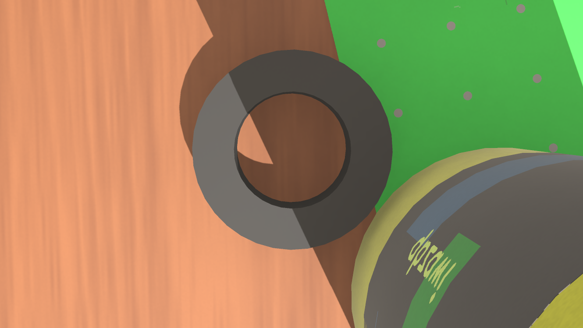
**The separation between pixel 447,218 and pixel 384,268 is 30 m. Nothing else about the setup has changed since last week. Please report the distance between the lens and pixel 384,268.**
~210 millimetres.

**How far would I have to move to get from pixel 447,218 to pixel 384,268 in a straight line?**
30 m can't be right. It looks like about 30 millimetres.

